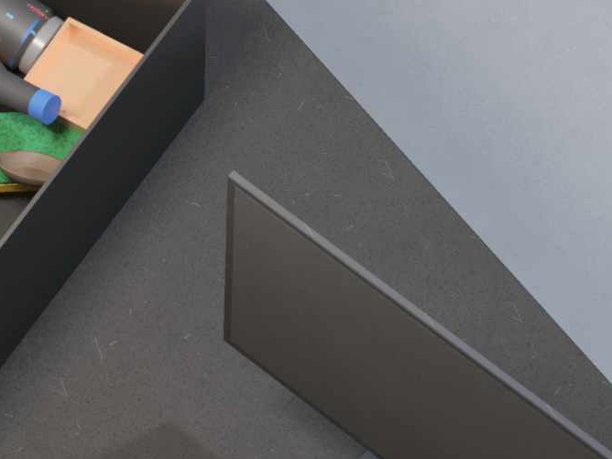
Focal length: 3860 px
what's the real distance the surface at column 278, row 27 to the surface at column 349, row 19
about 3.5 ft

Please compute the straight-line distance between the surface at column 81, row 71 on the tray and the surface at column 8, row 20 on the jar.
about 0.3 ft

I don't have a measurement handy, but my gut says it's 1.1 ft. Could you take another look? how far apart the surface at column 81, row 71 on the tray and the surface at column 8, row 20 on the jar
about 0.3 ft

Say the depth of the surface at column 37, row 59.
about 12.4 ft

